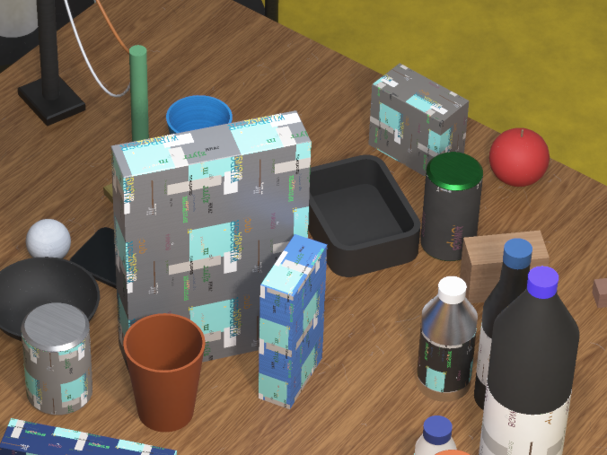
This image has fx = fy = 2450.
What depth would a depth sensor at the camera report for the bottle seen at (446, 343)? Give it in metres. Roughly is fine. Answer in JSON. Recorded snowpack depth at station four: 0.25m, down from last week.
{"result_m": 2.7}

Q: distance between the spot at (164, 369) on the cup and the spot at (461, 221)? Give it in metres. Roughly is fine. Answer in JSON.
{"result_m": 0.4}

